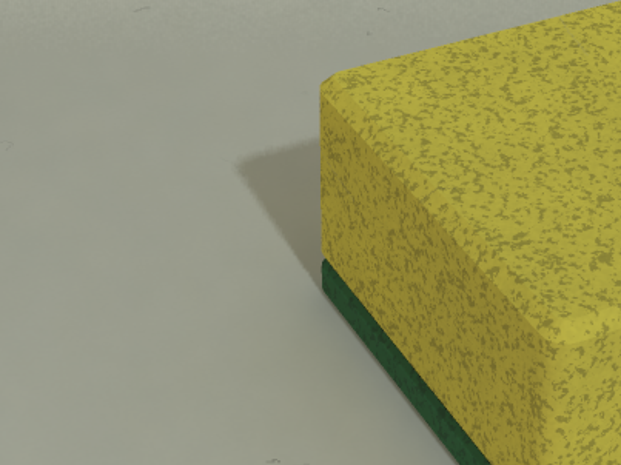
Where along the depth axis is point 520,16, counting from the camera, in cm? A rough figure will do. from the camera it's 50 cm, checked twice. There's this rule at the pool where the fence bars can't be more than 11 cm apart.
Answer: 50 cm
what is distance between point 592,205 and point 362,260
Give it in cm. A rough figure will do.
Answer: 6 cm
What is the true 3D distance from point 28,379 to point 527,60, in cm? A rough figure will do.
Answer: 12 cm
